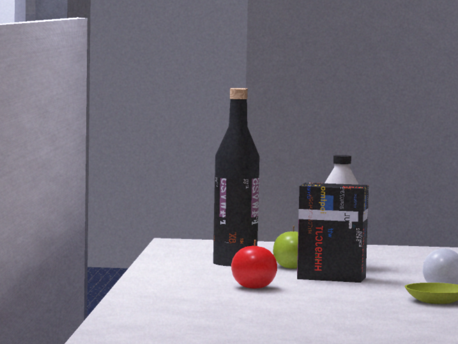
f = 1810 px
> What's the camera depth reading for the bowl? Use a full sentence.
Along the camera's viewing axis, the bowl is 2.72 m out.
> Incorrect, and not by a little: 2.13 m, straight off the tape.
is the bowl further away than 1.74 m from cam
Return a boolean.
True
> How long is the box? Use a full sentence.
The true length of the box, not its pixel size, is 0.12 m.
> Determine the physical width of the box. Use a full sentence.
Measured across, the box comes to 0.09 m.
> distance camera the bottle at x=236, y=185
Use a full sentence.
The bottle at x=236, y=185 has a depth from the camera of 2.41 m.
